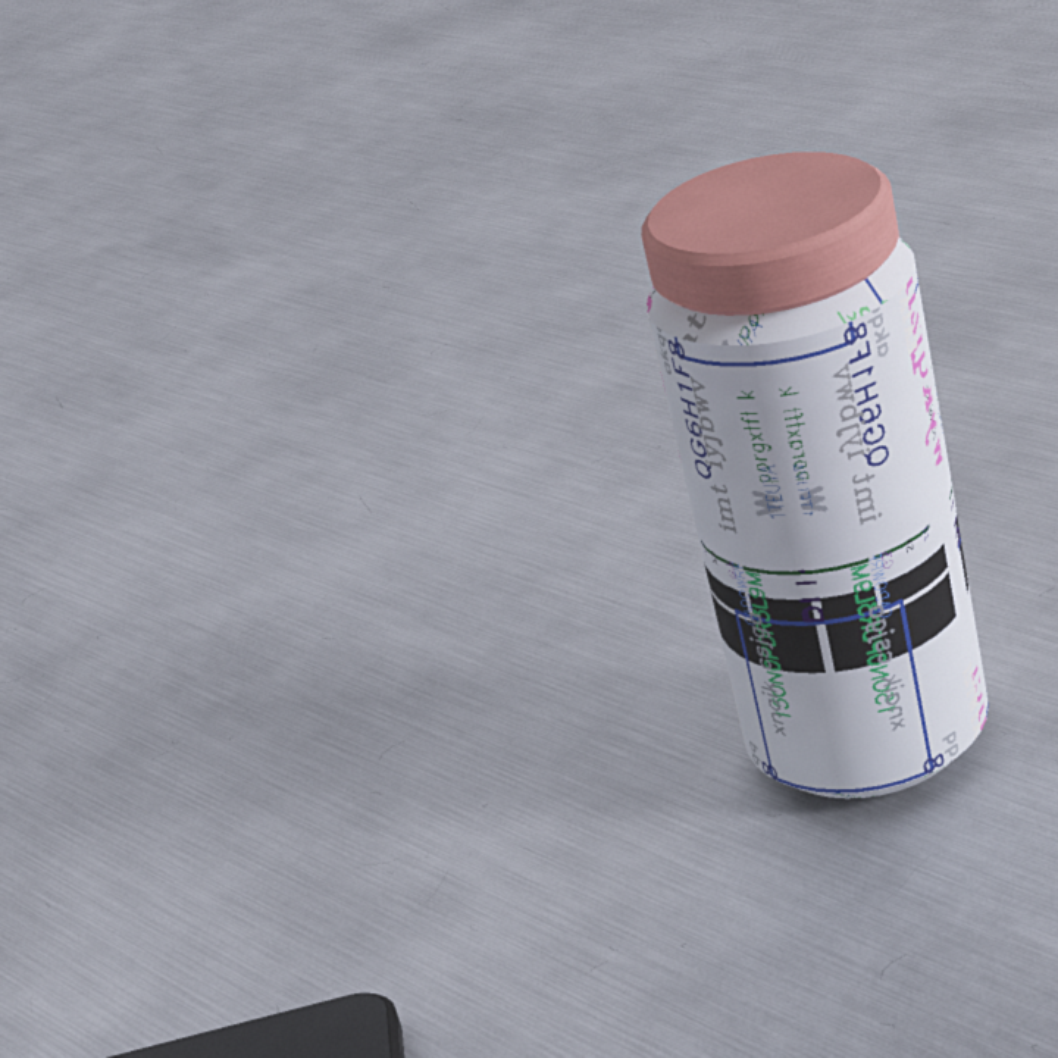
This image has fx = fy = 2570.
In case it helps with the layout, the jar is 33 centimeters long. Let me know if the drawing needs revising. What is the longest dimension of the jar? 33 centimeters
